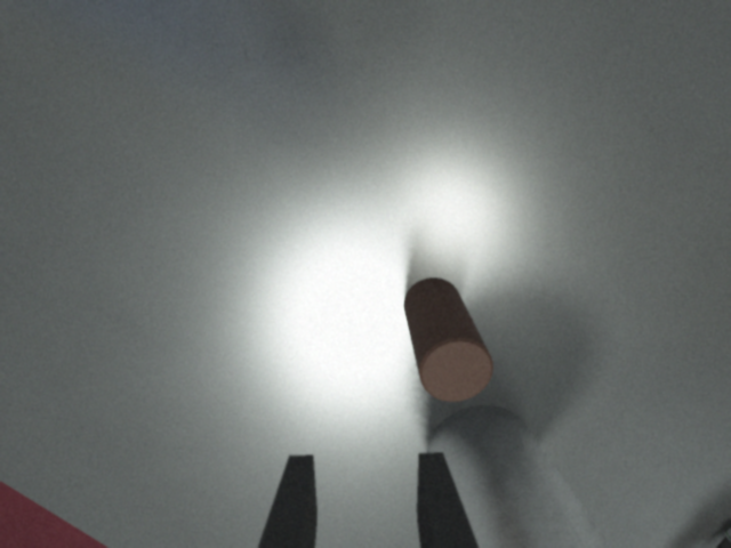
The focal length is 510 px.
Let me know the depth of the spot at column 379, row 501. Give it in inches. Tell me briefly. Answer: In camera coordinates, the spot at column 379, row 501 has a depth of 9.9 inches.
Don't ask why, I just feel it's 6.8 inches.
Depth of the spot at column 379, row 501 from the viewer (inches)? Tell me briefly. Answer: The z-distance from the camera to the spot at column 379, row 501 is 9.9 inches.
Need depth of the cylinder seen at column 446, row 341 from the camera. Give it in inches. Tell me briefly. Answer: Measured from the camera, the cylinder seen at column 446, row 341 is 6.3 inches away.
